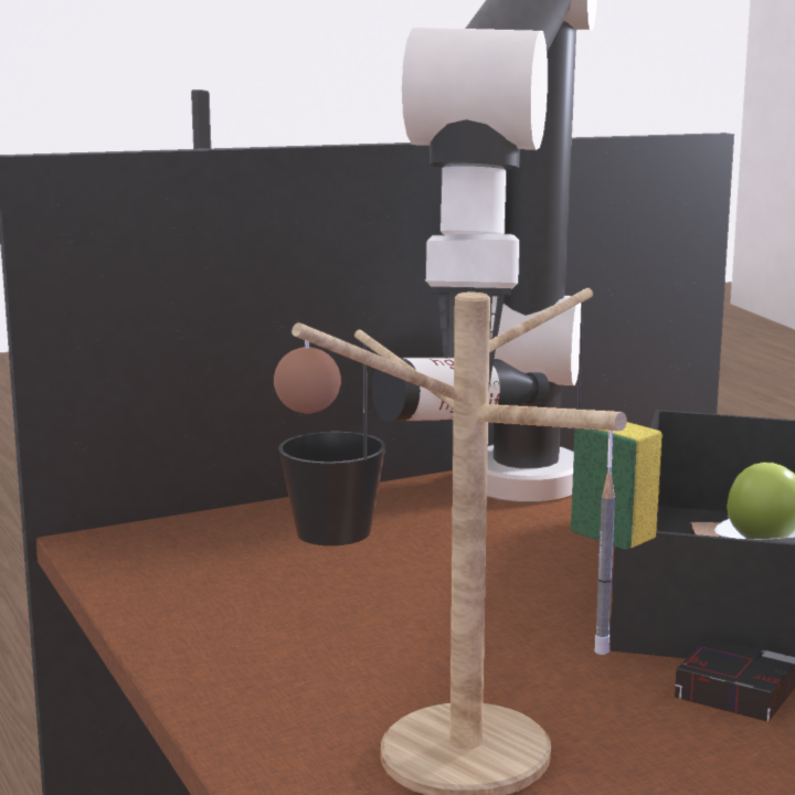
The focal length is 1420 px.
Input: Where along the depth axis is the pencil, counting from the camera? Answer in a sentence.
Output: The distance between the lens and the pencil is 97.6 cm.
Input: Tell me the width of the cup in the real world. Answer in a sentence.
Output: The width of the cup is 7.3 cm.
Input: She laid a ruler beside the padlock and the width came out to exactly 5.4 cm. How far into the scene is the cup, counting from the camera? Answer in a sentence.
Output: The cup is at a depth of 113.2 cm.
